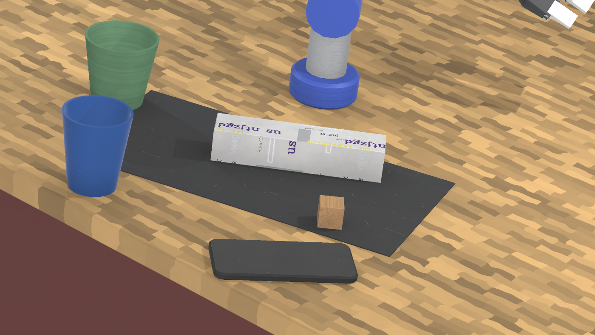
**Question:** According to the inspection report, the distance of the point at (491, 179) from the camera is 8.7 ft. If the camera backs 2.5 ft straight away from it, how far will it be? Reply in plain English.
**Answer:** Going by the figure you gave, it's 11.2 ft.

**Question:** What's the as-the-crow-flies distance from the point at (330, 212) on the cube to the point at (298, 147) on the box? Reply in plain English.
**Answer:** A string stretched from the point at (330, 212) on the cube to the point at (298, 147) on the box would measure 0.4 ft.

